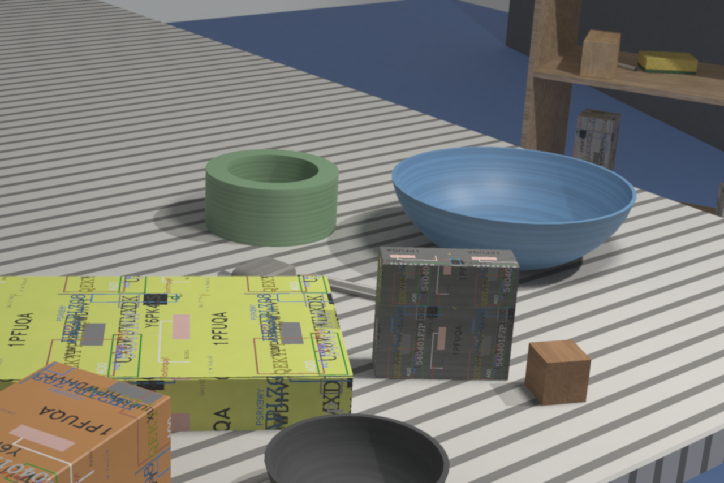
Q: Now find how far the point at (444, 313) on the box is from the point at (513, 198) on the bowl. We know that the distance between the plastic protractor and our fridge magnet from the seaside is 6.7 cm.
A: 31.7 cm.
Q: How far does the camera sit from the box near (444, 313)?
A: 78.1 cm.
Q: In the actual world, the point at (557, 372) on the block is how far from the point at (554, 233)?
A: 17.4 cm.
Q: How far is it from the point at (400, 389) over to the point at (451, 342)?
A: 4.4 cm.
